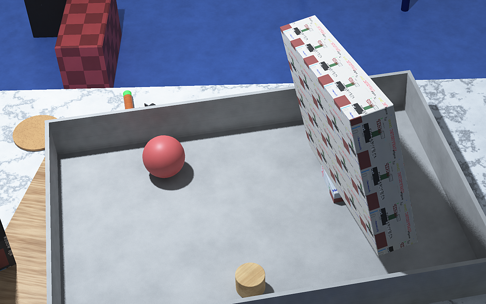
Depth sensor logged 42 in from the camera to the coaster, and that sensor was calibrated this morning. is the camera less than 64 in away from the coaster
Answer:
Yes.
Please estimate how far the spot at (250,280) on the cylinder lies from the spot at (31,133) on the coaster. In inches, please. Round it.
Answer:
Approx. 15 in.
